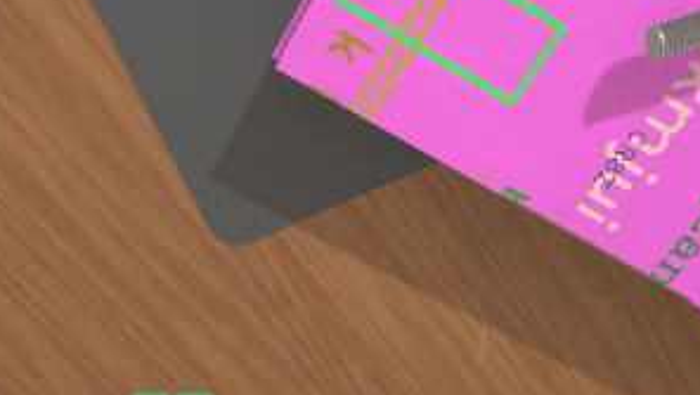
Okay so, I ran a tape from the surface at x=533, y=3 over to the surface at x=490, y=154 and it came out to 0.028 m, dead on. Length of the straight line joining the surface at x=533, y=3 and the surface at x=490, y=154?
0.028 m
